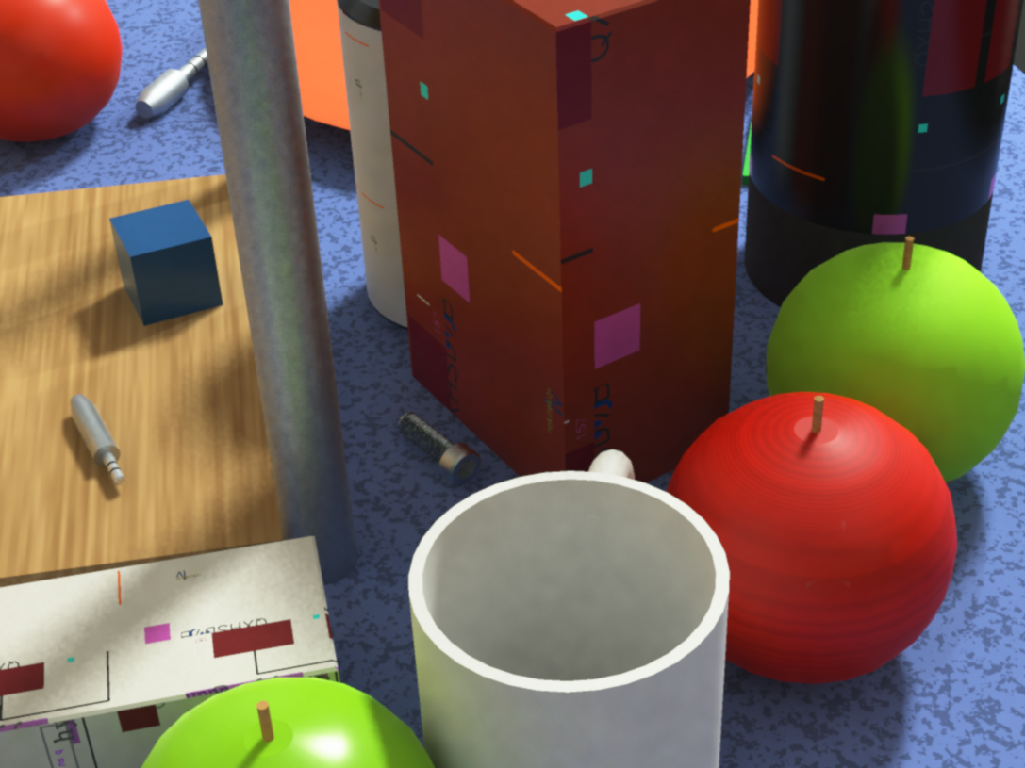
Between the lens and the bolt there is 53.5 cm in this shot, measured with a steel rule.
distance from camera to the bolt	53.5 cm
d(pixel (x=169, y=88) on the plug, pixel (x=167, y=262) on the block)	18 cm
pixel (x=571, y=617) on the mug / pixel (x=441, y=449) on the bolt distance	11.2 cm
